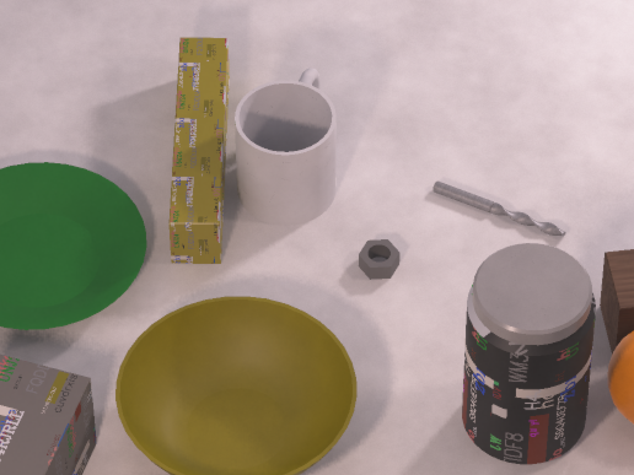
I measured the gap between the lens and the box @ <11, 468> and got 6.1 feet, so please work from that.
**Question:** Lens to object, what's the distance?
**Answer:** It's 6.1 feet, as stated.

